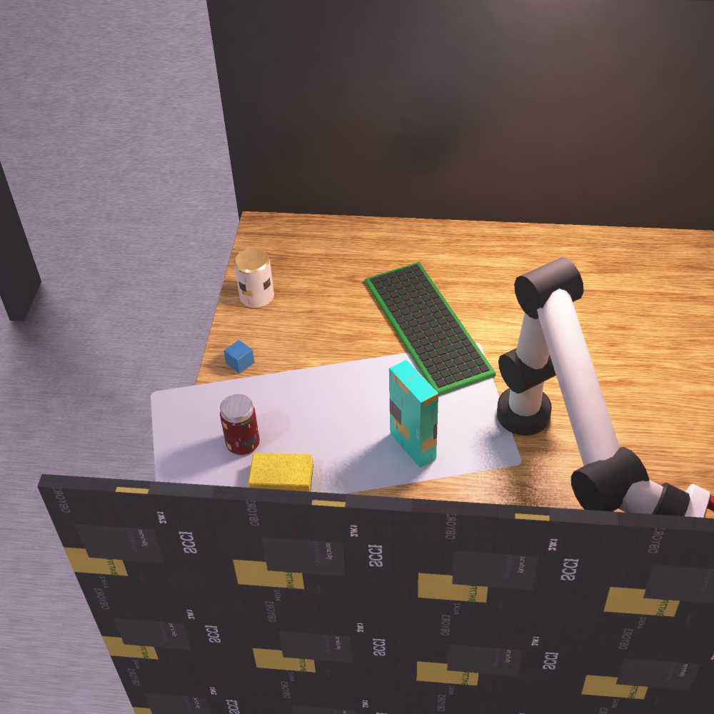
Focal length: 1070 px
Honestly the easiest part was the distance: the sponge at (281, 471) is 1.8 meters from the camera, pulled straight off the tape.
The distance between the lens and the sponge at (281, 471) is 1.8 meters.
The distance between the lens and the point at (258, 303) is 2.1 meters.
